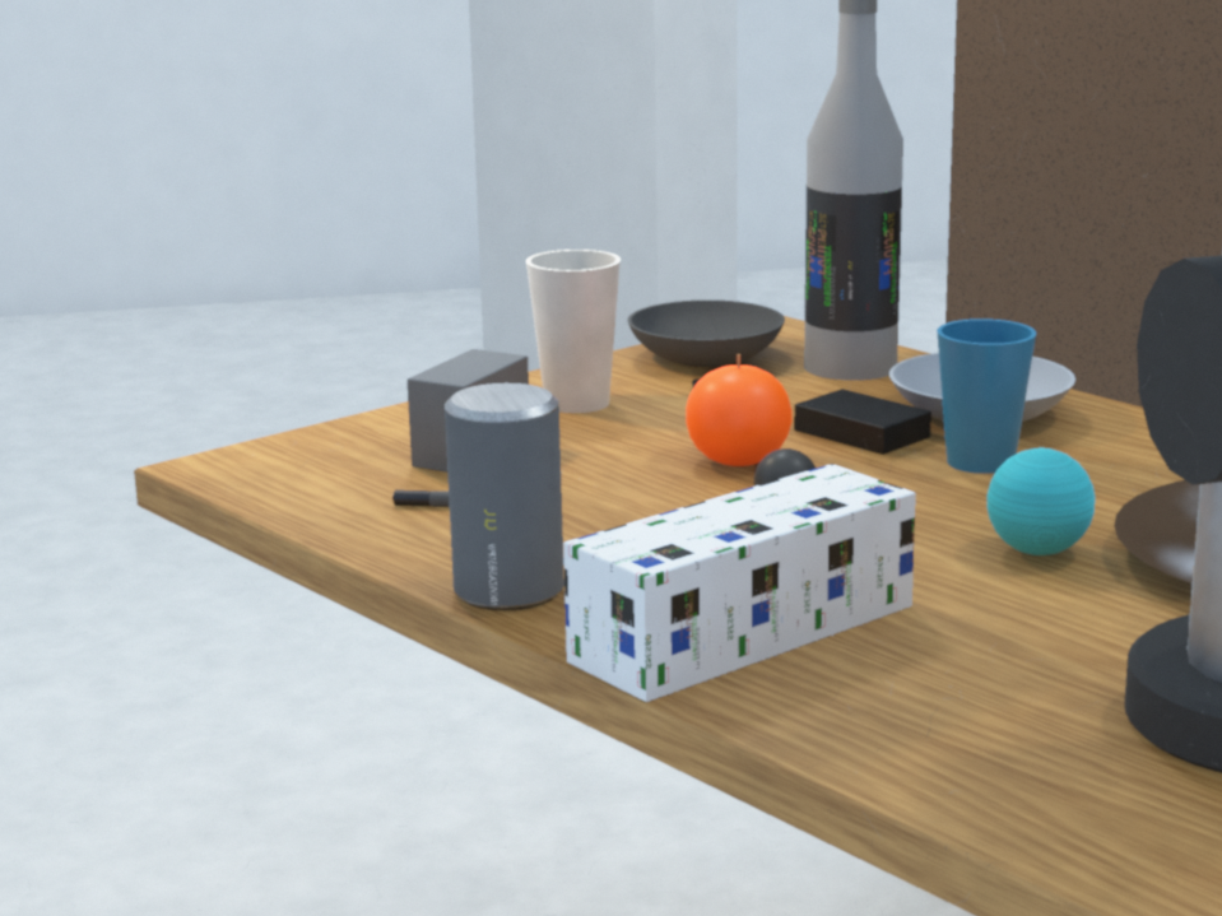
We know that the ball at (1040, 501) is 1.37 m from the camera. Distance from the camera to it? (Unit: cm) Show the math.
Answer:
Depth ≈ 137.0 cm, as given
No estimate is needed, so the answer is 137.0 cm.
